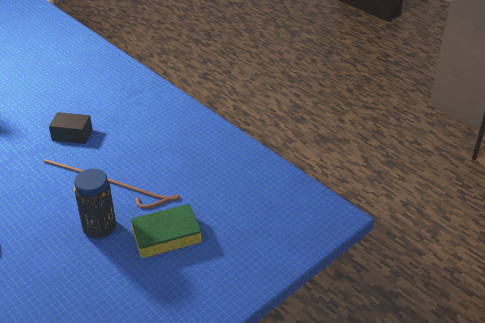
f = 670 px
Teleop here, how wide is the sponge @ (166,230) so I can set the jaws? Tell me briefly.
Around 7.5 centimeters, I'd say.
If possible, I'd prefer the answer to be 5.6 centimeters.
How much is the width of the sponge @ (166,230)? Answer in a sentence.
My estimate is 7.5 centimeters.
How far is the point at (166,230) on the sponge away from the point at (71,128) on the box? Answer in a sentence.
My estimate is 35.5 centimeters.
